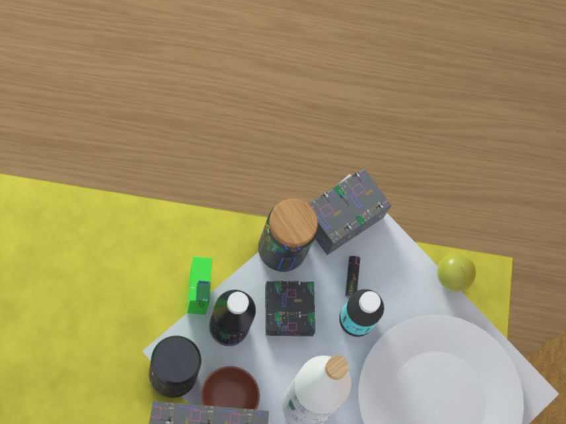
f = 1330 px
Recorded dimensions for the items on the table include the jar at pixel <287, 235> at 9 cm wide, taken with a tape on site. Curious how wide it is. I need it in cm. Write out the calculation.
Actual span = 9.0 cm (your figure)
There's nothing to calculate: the width is 9.0 cm.
